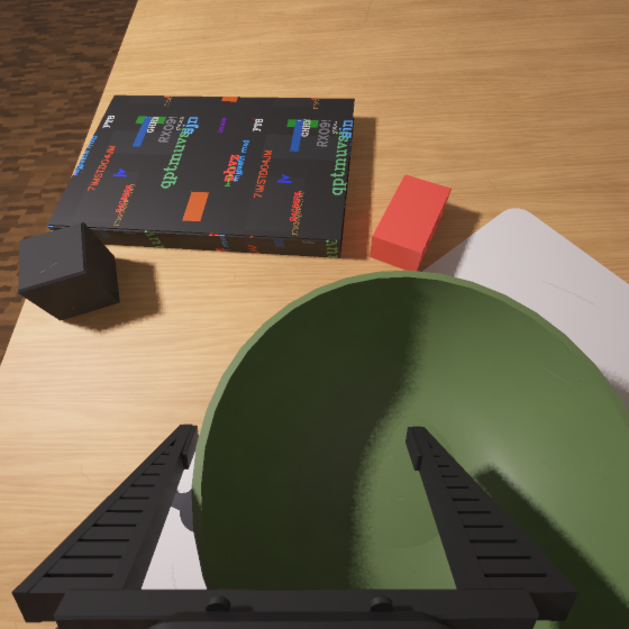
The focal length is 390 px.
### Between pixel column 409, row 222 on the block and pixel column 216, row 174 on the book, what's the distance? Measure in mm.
Approximately 121 millimeters.

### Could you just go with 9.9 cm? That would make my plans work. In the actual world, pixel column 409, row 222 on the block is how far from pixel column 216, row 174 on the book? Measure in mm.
Approximately 121 millimeters.

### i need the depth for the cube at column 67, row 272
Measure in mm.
Approximately 189 millimeters.

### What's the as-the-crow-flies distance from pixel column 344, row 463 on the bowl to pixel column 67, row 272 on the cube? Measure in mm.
Approximately 160 millimeters.

